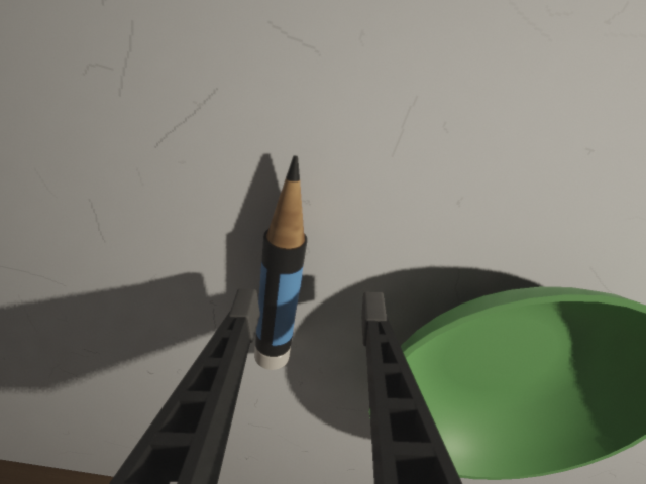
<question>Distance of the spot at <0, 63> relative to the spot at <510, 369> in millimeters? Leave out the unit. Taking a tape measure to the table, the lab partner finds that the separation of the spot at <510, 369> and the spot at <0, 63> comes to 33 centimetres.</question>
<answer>330</answer>
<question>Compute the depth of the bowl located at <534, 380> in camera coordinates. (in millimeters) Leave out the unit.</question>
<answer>260</answer>
